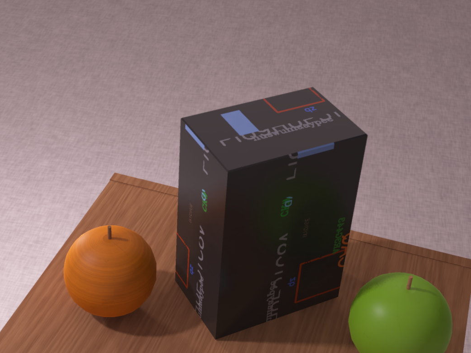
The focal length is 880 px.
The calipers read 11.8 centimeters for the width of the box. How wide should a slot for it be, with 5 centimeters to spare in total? 16.8 centimeters
